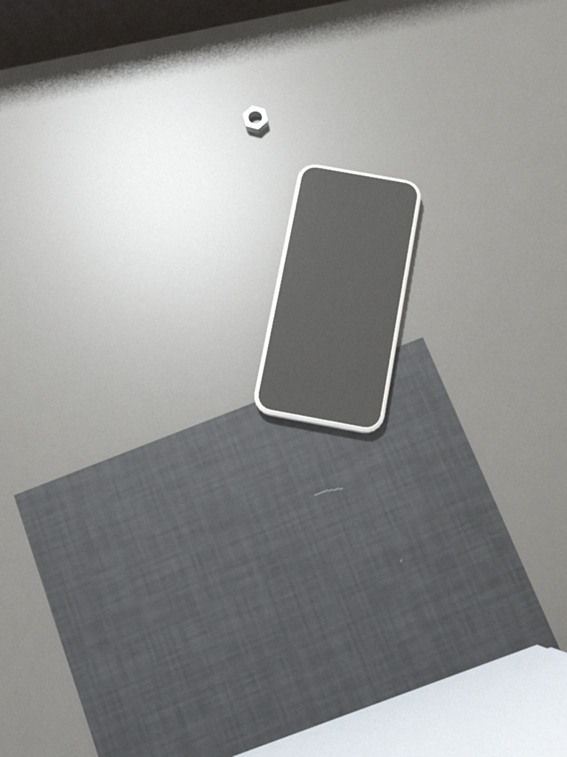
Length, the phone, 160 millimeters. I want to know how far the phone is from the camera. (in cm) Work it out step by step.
Real span: about 16.0 cm (your figure)
Endpoints: (315, 424), (362, 173)
Span in the image = sqrt((362 - 315)^2 + (424 - 173)^2) = 255 px
Focal length: about 840 px
Depth = focal length * real span / span in the image = 840 * 16.0 / 255 = 52.7 cm
